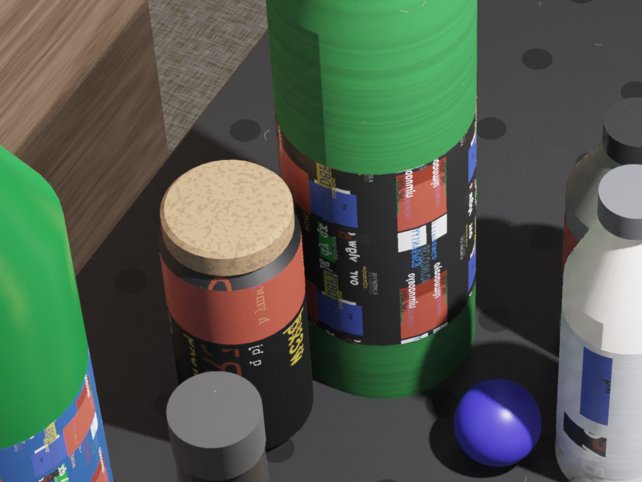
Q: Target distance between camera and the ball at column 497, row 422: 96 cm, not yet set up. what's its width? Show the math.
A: Distance from the camera ≈ 107.5 cm
Opposite edges: (454, 422), (541, 422)
Apparent span = 541 − 454 = 87 px
Focal length ≈ 2380 px
Actual span = distance from the camera × apparent span / focal length = 107.5 × 87 / 2380 = 3.9 cm
